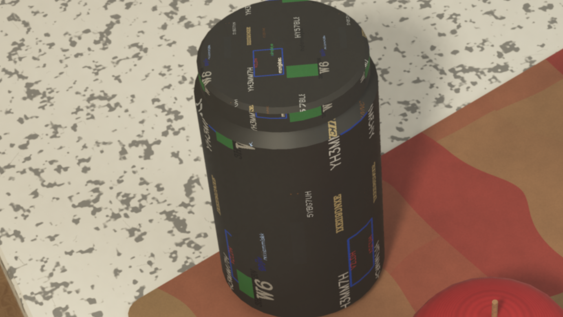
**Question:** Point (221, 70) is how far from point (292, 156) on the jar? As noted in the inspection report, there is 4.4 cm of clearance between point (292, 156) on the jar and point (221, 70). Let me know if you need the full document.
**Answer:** 4.4 cm.

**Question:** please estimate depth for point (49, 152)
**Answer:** 73.1 cm.

